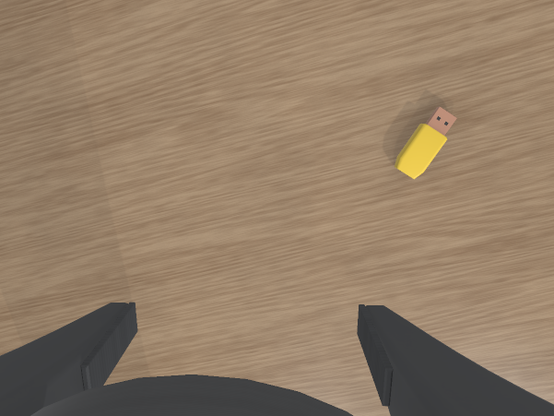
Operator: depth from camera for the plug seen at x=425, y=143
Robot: About 0.215 m.
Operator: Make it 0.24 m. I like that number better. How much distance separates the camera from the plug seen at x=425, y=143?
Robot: About 0.215 m.
